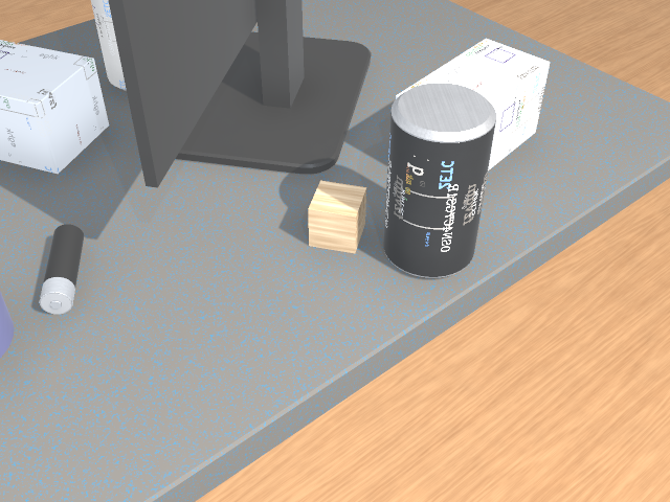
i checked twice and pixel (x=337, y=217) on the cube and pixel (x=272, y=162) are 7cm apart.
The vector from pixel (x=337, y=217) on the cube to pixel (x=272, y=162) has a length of 7cm.
